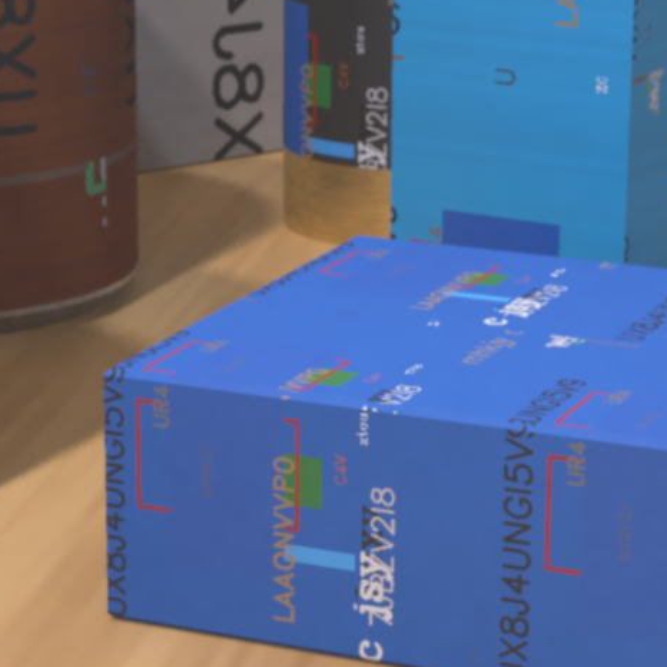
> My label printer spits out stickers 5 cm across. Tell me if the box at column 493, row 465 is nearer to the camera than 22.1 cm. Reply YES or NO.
NO
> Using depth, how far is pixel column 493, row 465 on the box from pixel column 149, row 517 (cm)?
4.4 cm
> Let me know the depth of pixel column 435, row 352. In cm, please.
33.9 cm
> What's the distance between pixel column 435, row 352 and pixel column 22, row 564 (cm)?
6.1 cm
